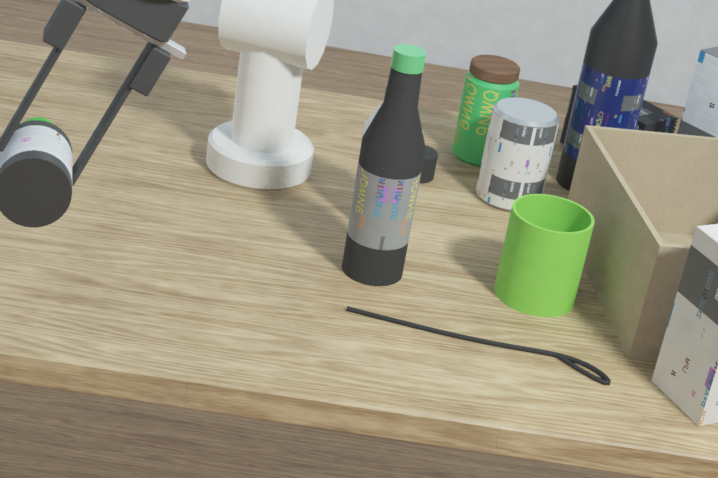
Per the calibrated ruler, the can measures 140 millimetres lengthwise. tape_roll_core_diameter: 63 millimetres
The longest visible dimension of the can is 140 millimetres.
